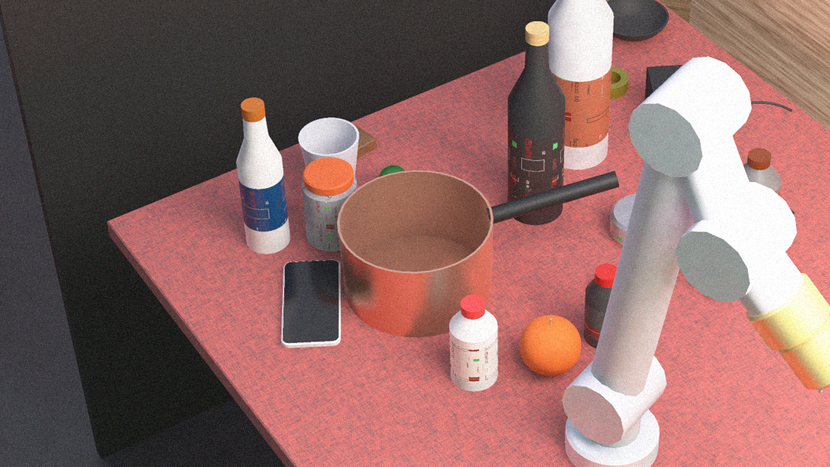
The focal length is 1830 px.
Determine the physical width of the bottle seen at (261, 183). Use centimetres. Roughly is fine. That'd be about 6 cm.
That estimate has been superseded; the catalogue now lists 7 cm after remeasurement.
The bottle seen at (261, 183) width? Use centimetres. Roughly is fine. Based on your figure, 7 cm.
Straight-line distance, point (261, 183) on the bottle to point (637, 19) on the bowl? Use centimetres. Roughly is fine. Straight line: 92 cm.
